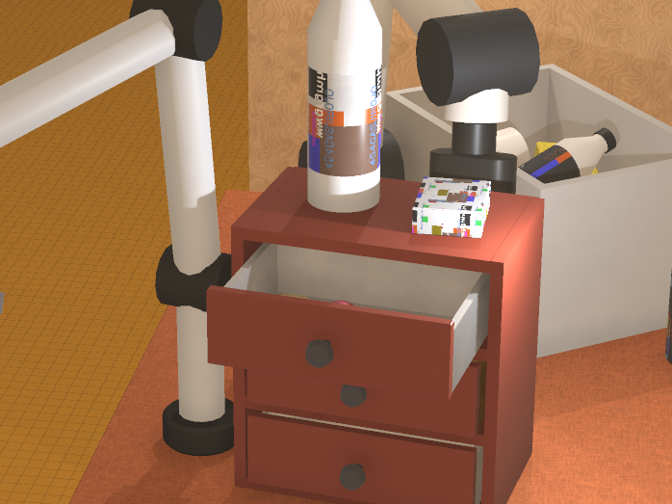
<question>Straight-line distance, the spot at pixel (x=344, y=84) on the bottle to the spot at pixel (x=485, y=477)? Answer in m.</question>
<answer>Around 0.43 m, point to point.</answer>
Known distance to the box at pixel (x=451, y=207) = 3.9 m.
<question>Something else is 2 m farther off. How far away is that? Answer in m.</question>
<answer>It works out to 5.9 m.</answer>
